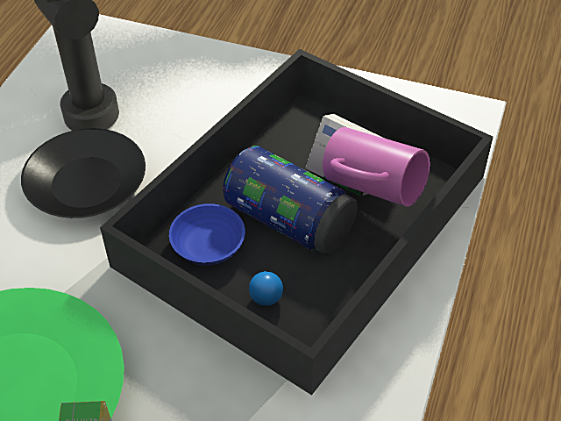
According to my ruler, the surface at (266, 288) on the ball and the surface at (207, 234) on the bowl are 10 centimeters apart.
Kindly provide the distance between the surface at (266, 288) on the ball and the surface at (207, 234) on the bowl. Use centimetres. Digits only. 10
